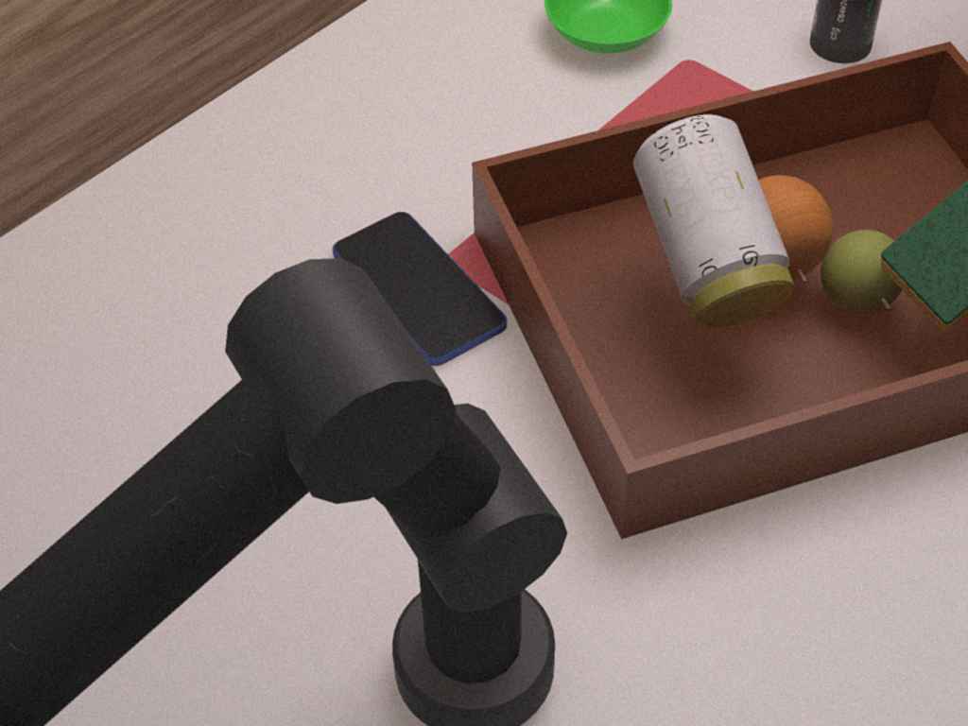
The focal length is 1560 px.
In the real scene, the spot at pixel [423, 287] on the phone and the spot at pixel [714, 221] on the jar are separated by 0.24 meters, point to point.
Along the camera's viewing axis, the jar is 1.039 meters out.
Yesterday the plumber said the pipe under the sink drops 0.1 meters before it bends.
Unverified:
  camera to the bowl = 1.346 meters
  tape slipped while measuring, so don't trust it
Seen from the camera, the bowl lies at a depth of 1.371 meters.
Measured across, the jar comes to 0.075 meters.
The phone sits 1.169 meters from the camera.
